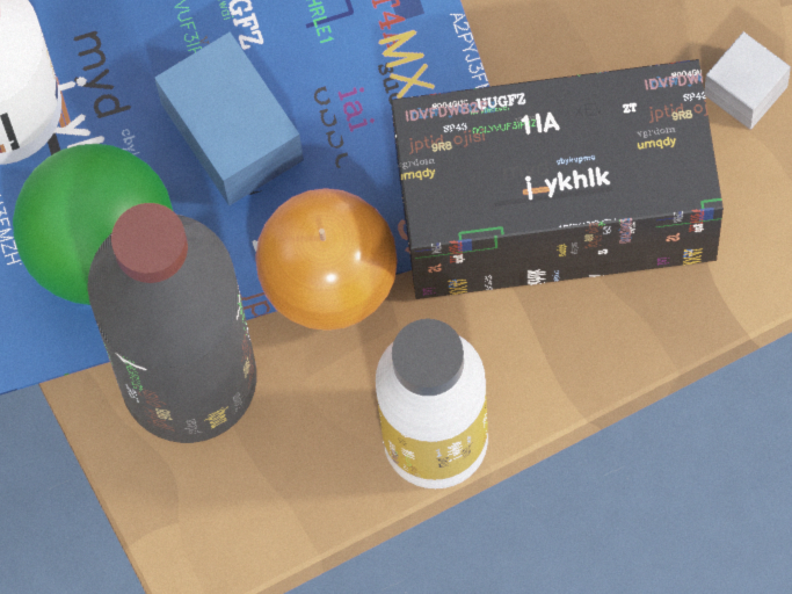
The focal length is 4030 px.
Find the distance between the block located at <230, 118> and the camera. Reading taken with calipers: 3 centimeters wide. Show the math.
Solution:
True size: about 3.0 cm (as stated)
Edges: (189, 145), (269, 91)
Apparent size = sqrt((269 - 189)^2 + (145 - 91)^2) = 97 px
Distance from the camera = focal length * true size / apparent size = 4030 * 3.0 / 97 = 124.6 cm
